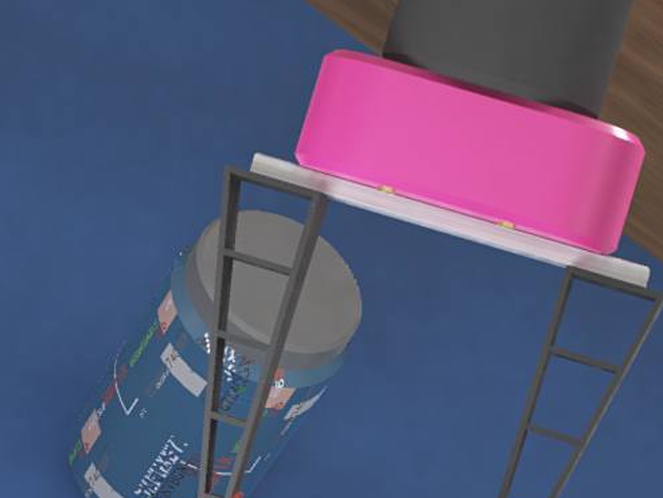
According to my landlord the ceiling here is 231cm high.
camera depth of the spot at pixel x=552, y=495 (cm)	92
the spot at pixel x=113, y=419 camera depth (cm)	134
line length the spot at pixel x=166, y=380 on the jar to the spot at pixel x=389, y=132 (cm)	41
